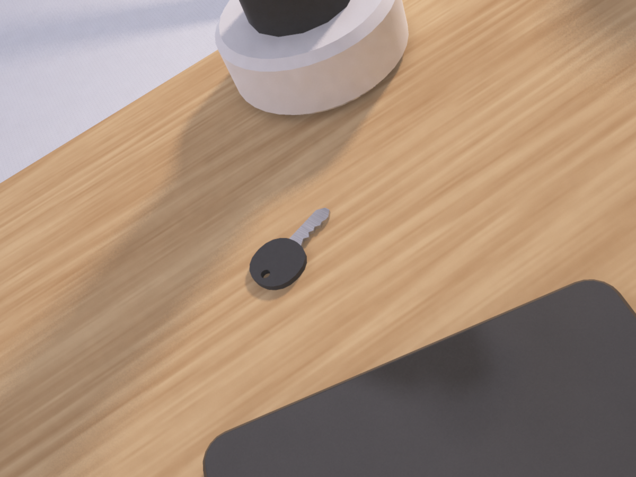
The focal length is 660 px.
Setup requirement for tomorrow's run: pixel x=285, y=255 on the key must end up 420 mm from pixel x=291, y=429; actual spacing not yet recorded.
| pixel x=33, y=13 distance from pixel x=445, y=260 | 2664 mm |
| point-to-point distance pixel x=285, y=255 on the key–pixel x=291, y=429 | 77 mm |
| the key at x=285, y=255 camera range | 269 mm |
